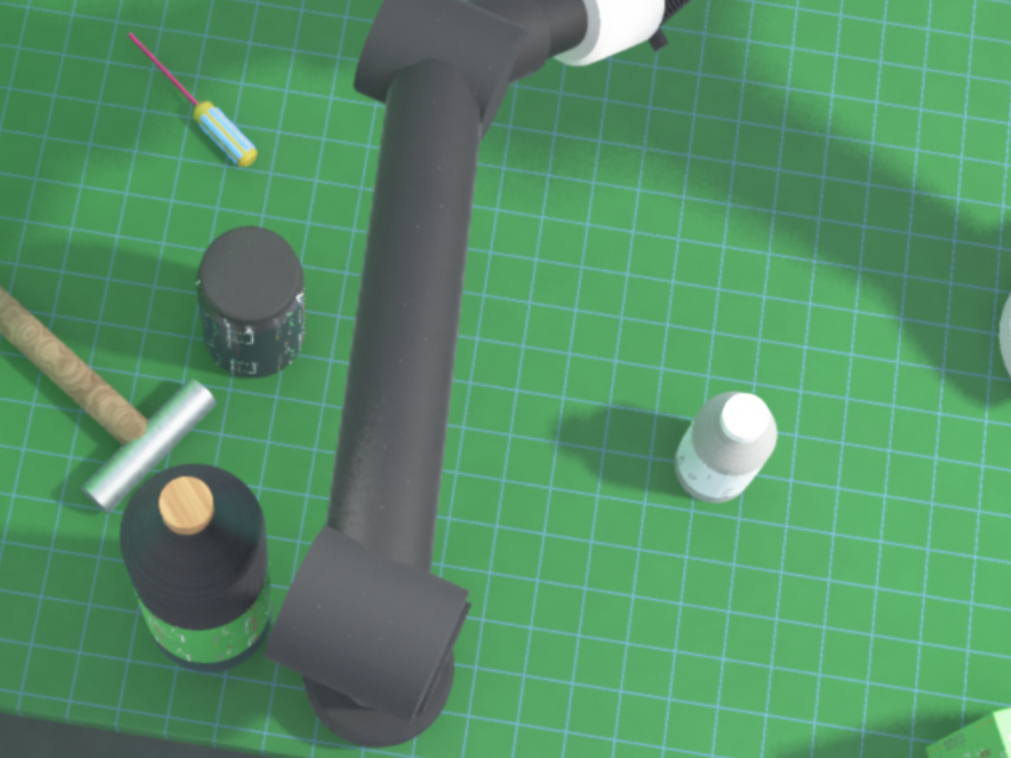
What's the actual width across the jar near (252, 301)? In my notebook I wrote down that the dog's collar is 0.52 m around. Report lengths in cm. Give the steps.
Depth ~ 150.2 cm
Edges: (199, 302), (304, 302)
Size in the image = 304 - 199 = 105 px
Focal length ~ 2220 px
Actual size = depth * size in the image / focal length = 150.2 * 105 / 2220 = 7.1 cm
